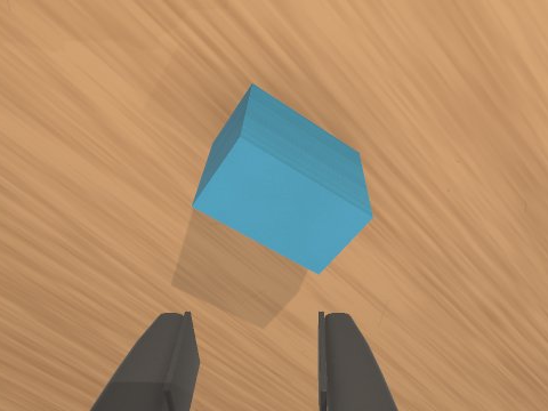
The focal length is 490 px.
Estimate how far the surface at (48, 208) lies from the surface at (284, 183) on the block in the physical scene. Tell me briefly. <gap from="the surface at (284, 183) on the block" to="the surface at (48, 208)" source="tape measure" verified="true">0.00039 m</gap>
I think there's been a mix-up: it looks like 0.112 m, not 0.00039 m.
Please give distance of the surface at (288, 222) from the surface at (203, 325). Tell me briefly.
Around 0.109 m, point to point.
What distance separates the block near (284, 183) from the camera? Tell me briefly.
Roughly 0.143 m from the viewpoint.
